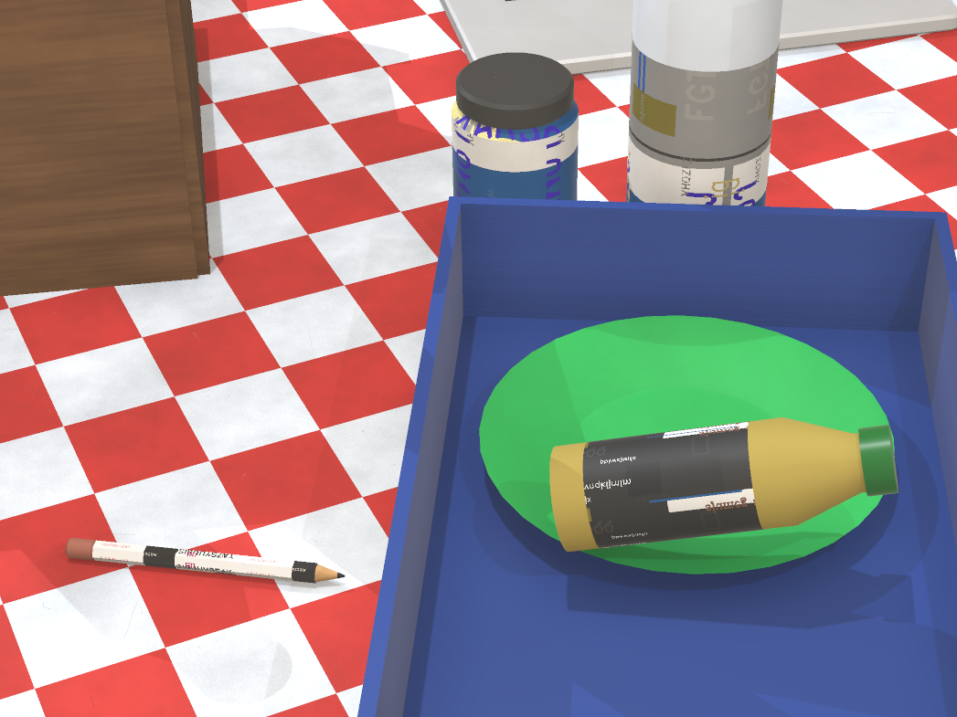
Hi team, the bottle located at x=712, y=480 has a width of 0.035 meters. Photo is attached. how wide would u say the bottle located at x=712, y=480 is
0.035 meters
